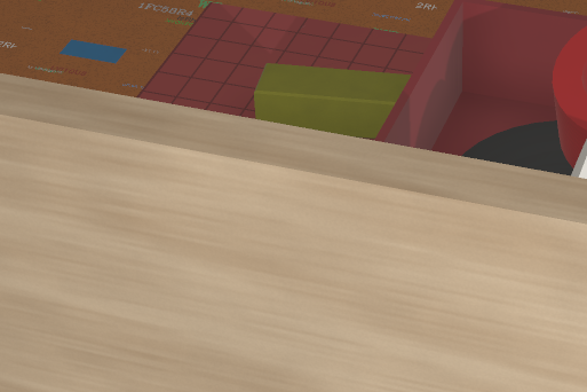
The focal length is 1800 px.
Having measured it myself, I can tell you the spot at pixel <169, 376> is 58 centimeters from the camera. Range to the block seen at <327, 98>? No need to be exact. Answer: 119 centimeters
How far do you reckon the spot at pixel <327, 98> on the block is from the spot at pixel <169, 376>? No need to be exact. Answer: 63 centimeters
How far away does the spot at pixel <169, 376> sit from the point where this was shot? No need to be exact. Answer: 58 centimeters
